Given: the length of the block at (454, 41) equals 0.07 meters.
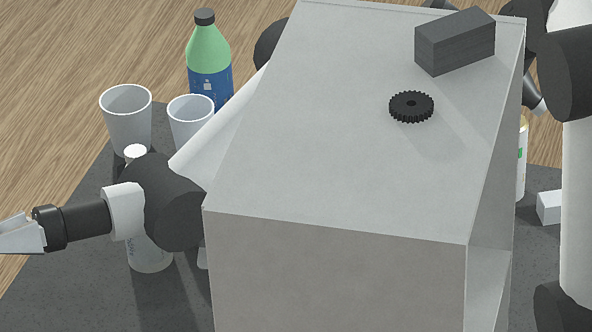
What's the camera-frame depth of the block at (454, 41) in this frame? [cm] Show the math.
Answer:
Physical span = 7.0 cm (your figure)
Opposite edges: (415, 55), (495, 26)
Span in the image = sqrt((495 - 415)^2 + (55 - 26)^2) = 85 px
Focal length: about 1580 px
Distance from the camera = focal length * physical span / span in the image = 1580 * 7.0 / 85 = 130.1 cm
